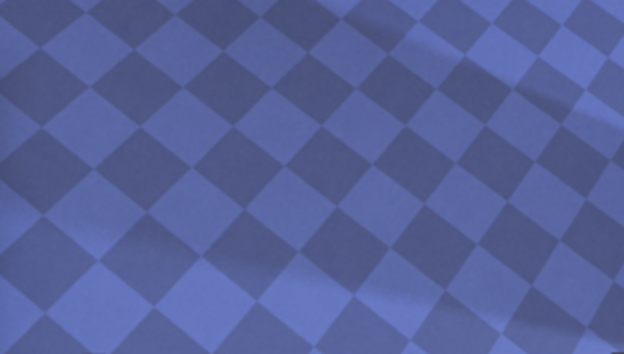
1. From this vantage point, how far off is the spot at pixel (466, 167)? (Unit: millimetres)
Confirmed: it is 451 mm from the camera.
Depth: 451 mm.
